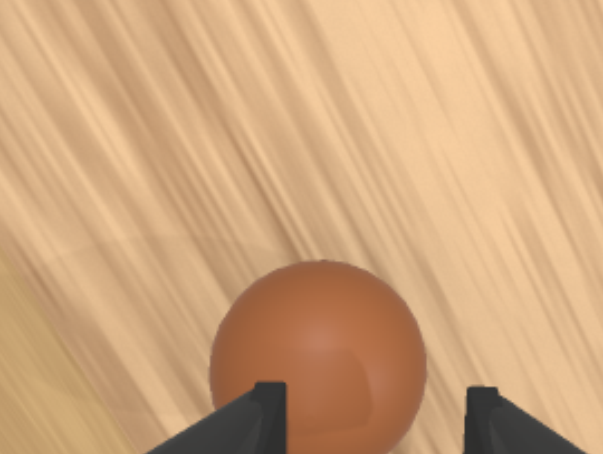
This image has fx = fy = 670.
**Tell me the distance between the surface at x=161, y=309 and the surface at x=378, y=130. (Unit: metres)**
0.085

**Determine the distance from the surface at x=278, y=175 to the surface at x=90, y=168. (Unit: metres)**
0.054

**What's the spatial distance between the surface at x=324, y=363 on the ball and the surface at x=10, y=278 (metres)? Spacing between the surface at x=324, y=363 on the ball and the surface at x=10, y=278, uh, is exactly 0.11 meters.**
0.11

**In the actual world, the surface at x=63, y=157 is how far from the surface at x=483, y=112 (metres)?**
0.119

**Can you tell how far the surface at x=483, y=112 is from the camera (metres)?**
0.182

